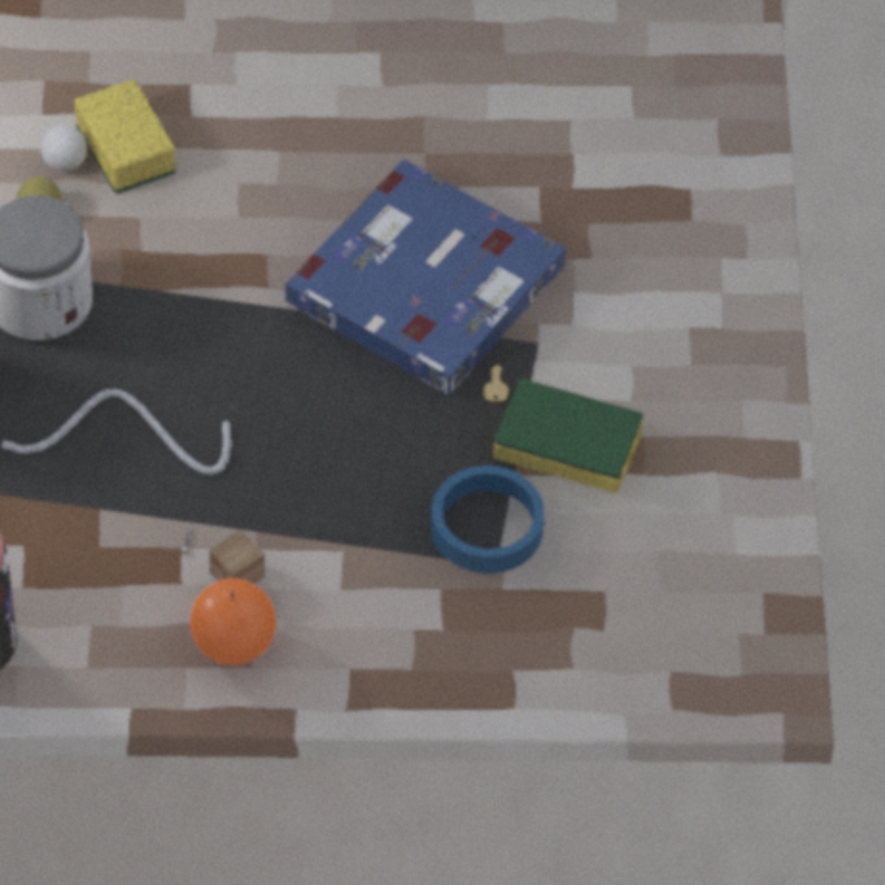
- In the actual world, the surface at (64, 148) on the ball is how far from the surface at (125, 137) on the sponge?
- approx. 0.05 m
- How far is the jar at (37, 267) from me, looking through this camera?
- approx. 3.57 m
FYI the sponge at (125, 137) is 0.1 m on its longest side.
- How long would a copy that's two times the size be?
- 0.2 m
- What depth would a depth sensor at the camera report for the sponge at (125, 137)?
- approx. 3.91 m
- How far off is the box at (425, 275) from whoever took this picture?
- approx. 3.83 m
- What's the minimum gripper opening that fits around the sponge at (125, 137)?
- approx. 0.07 m
